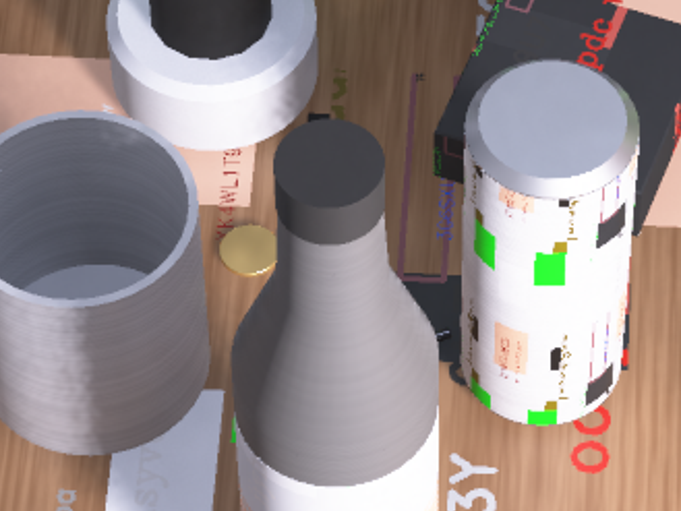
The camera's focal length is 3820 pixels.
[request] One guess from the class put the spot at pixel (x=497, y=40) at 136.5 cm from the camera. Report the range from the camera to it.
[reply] It's about 131 cm away.
